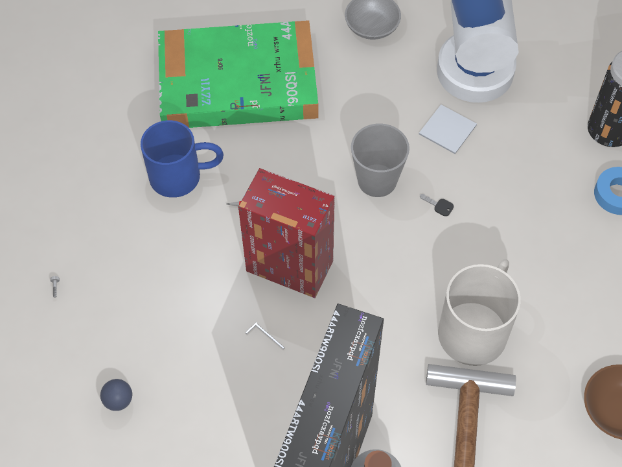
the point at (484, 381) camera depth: 1.37 m
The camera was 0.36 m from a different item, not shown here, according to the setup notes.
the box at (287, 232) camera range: 1.33 m
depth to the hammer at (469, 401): 1.35 m
